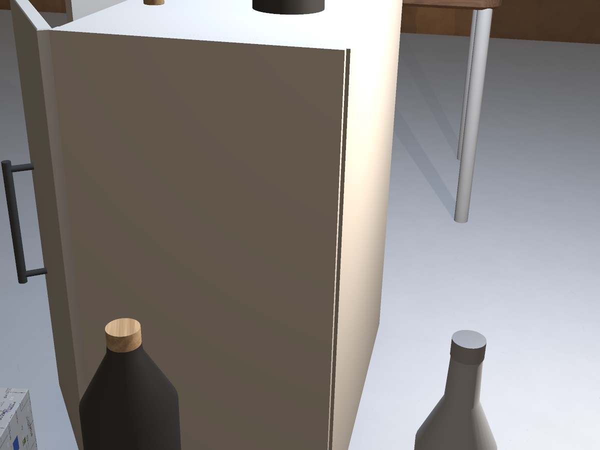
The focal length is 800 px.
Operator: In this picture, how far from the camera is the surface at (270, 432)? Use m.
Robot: 0.85 m
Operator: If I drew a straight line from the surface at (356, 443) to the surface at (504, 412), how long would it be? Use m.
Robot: 0.217 m
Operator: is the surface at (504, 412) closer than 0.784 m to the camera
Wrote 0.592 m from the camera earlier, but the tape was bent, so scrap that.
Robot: no
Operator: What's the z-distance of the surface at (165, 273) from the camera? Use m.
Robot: 0.797 m
